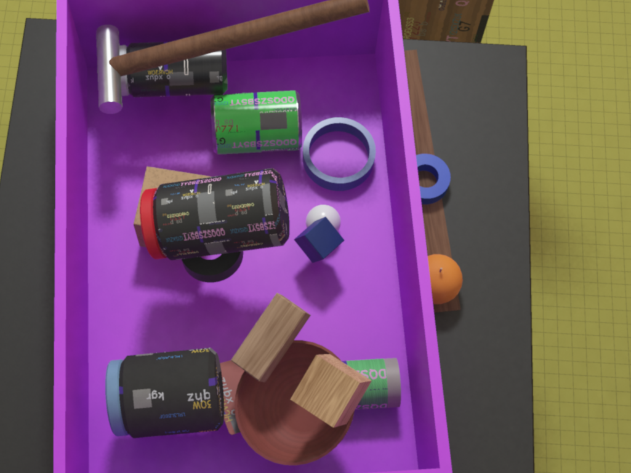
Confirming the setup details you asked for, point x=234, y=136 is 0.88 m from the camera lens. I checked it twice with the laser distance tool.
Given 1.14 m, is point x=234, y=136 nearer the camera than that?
yes
